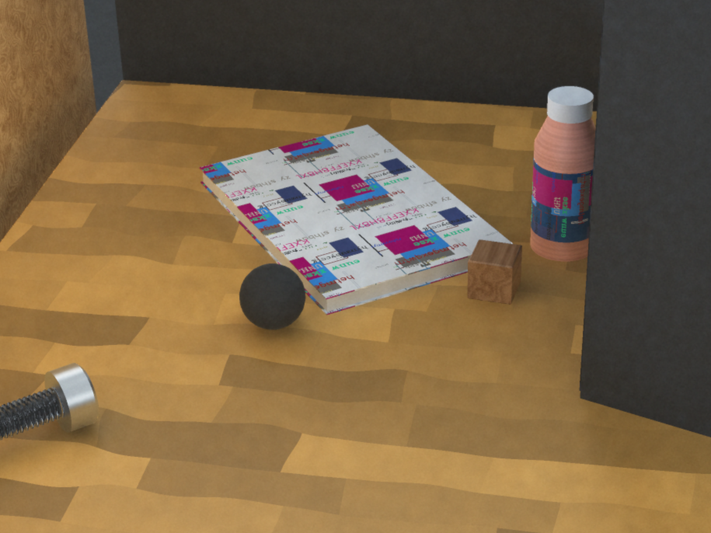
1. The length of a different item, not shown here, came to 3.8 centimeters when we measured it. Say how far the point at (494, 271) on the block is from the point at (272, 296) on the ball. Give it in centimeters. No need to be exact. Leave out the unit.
15
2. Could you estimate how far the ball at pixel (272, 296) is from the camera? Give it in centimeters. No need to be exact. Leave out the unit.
103
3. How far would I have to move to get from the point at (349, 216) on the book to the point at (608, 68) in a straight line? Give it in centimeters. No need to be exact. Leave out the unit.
32
